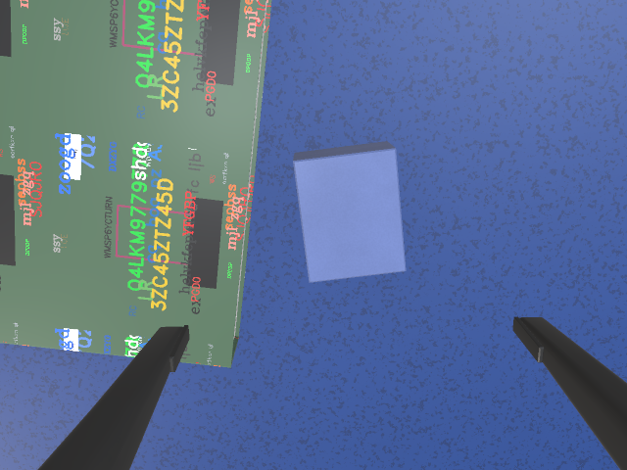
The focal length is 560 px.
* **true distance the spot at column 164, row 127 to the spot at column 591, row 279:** 22.4 cm
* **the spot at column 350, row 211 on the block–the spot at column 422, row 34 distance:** 8.8 cm
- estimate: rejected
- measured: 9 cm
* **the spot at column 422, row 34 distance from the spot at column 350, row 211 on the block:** 9 cm
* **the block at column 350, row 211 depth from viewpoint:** 25.1 cm
